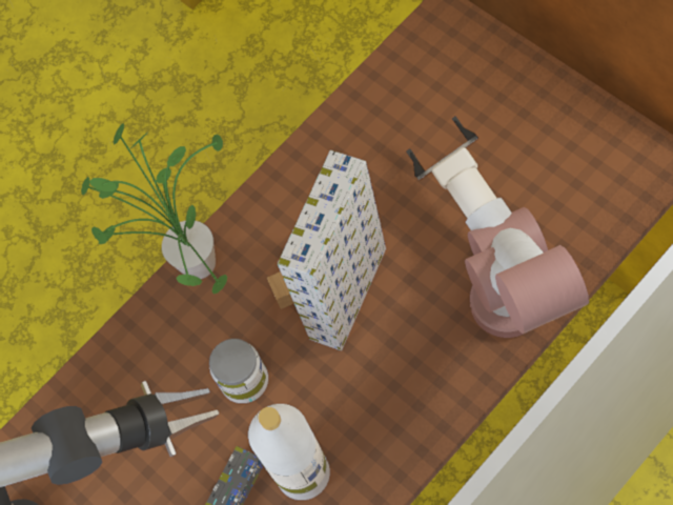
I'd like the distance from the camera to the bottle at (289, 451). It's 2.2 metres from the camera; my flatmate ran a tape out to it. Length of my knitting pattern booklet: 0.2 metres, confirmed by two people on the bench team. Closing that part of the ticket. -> 2.2 metres
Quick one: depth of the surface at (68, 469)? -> Approximately 2.2 metres
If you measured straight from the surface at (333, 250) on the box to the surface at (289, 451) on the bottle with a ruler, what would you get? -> Approximately 0.4 metres
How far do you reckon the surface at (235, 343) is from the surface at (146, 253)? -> Approximately 1.4 metres
